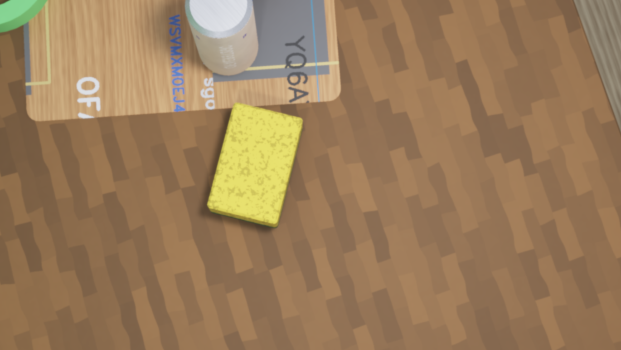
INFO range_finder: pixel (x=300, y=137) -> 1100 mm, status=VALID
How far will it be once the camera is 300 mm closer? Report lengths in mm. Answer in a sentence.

That would be 800 mm.

